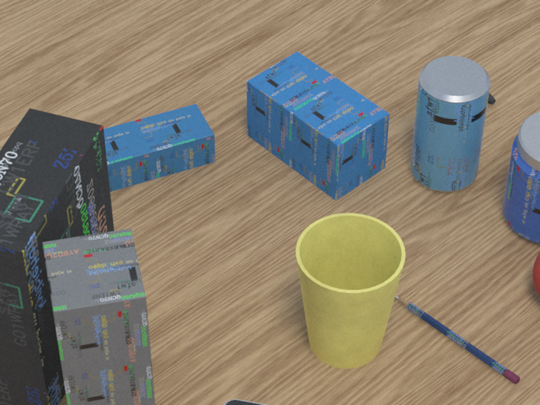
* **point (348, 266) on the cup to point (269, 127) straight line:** 22 cm.
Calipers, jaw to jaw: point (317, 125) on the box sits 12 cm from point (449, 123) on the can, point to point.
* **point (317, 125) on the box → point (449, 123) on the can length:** 12 cm.
